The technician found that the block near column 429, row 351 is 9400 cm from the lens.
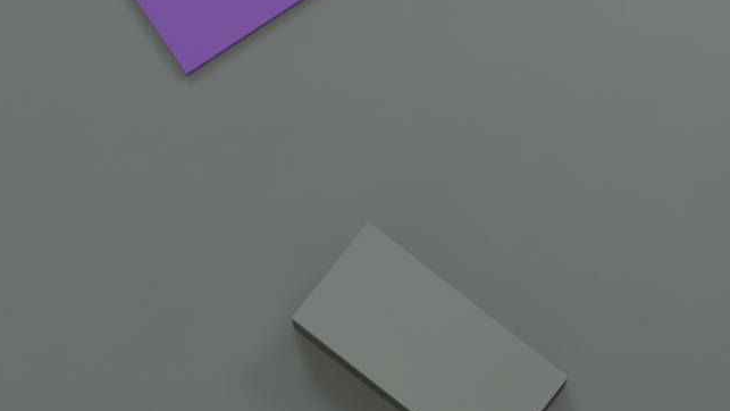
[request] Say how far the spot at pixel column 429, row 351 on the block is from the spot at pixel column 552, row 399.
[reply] 4 cm.
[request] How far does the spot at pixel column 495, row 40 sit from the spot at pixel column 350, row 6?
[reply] 4 cm.
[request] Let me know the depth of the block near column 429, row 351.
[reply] I think there's been a mix-up: it looks like 97 cm, not 9400 cm.
